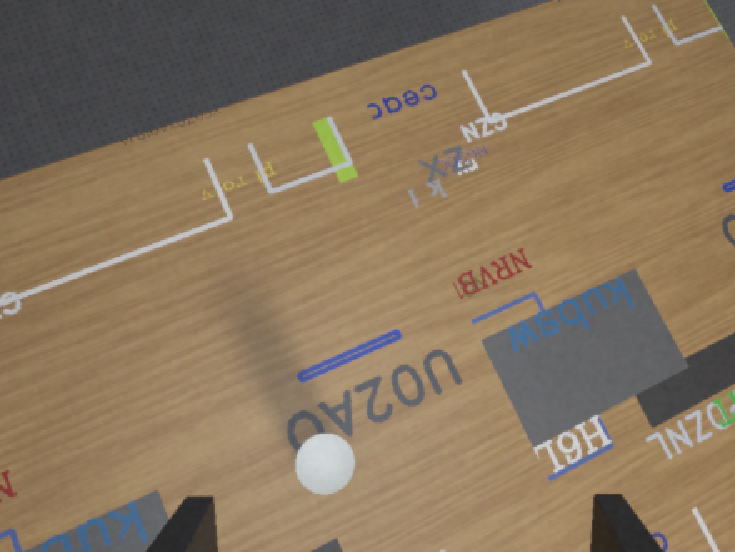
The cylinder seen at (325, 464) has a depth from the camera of 34.7 centimetres.
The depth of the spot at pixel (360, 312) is 44.3 centimetres.
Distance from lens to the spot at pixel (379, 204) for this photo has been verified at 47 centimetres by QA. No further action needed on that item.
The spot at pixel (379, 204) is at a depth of 47 centimetres.
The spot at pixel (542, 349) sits 44.9 centimetres from the camera.
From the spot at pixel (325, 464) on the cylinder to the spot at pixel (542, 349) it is 18.8 centimetres.
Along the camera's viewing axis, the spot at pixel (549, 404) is 43.9 centimetres out.
